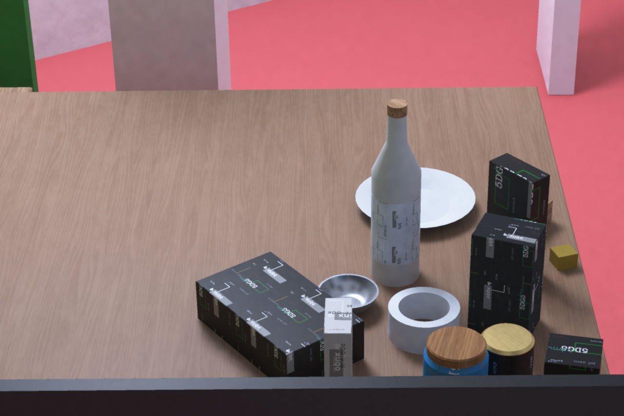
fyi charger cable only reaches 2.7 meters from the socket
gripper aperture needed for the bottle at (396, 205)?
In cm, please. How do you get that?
Depth ≈ 243.7 cm
Edge pixels: (371, 192), (420, 193)
Size in the image = √((420 − 371)² + (193 − 192)²) = 49 px
Focal length ≈ 1610 px
Physical size = depth × size in the image ÷ focal length = 243.7 × 49 ÷ 1610 = 7.4 cm
